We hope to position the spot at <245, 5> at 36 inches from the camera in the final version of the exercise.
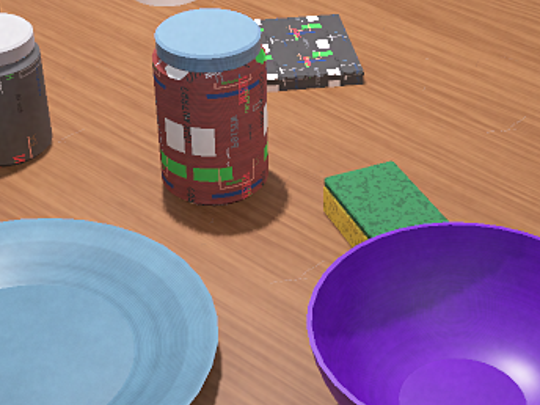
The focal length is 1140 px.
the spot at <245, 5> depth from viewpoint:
46.5 inches.
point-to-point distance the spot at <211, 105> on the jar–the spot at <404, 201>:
6.2 inches.
